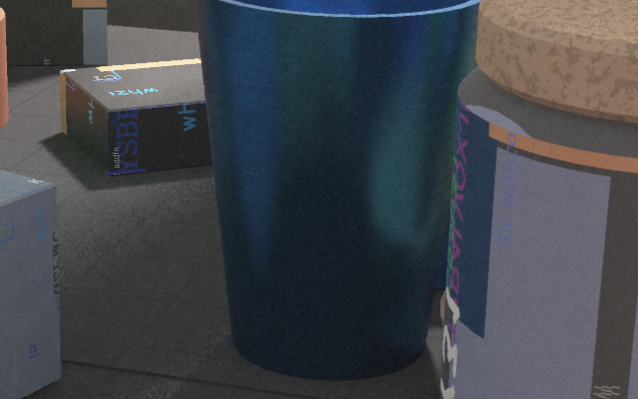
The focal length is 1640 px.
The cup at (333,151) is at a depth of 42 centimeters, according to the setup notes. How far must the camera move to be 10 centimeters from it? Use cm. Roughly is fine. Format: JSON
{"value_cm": 32}
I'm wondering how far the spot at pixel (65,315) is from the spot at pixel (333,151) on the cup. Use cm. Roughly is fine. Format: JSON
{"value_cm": 11}
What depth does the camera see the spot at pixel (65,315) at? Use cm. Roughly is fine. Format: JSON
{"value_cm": 49}
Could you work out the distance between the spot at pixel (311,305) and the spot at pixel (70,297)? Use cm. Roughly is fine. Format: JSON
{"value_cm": 9}
